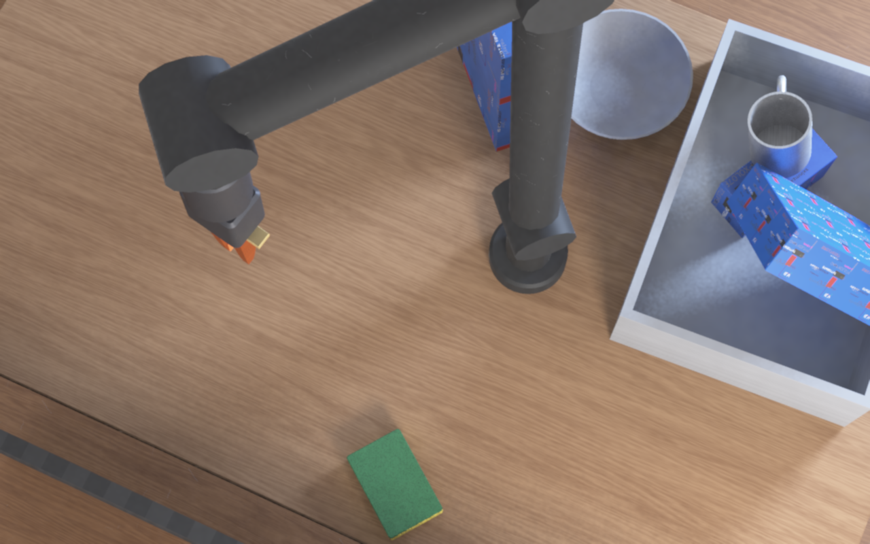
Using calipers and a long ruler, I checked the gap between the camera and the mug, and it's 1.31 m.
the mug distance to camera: 1.31 m.
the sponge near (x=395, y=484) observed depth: 1.27 m.
